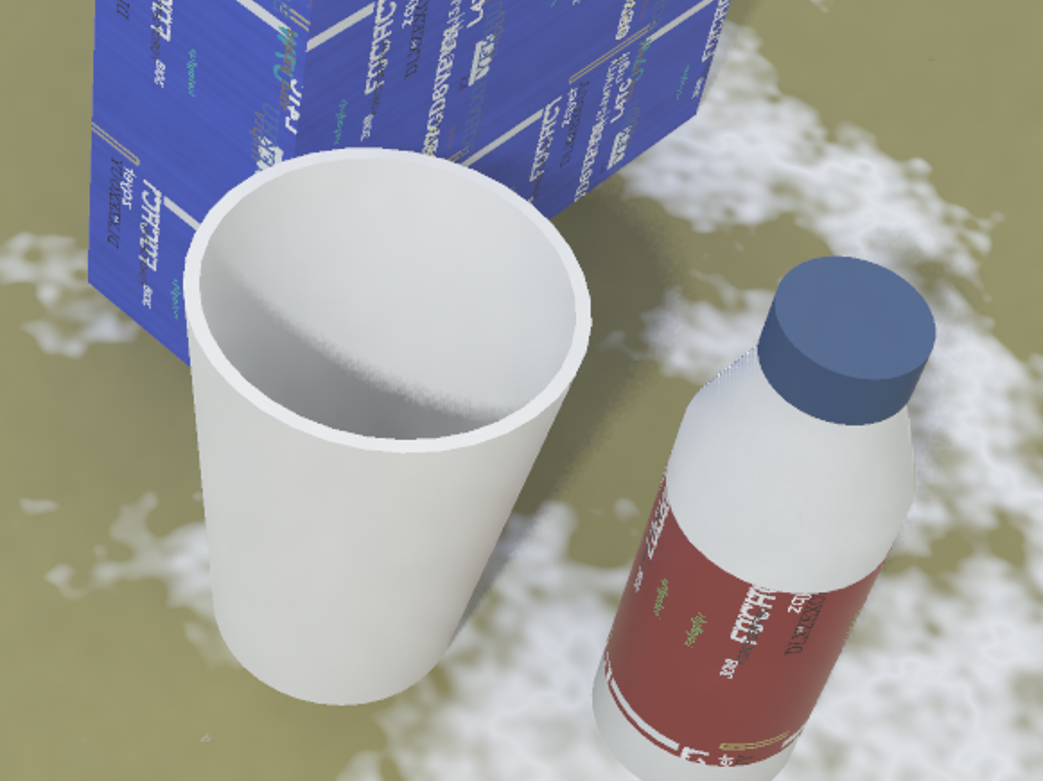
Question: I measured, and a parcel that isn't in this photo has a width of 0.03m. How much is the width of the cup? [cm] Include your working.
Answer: Distance from the camera ≈ 43.4 cm
Opposite edges: (197, 441), (558, 406)
Size in pixels = √((558 − 197)² + (441 − 406)²) = 363 px
Focal length ≈ 2250 px
Real size = distance from the camera × size in pixels ÷ focal length = 43.4 × 363 ÷ 2250 = 7.0 cm
